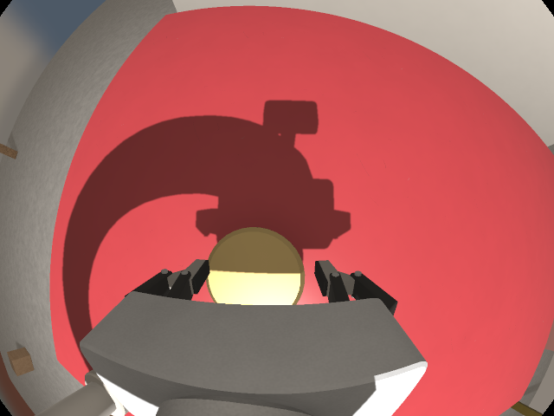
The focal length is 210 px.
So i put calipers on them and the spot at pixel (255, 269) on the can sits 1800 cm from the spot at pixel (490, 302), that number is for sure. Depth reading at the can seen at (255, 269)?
I'd estimate 16.4 cm.
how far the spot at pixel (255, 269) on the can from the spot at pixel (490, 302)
Roughly 35.5 cm. The 1800 cm figure must have the wrong number or unit.
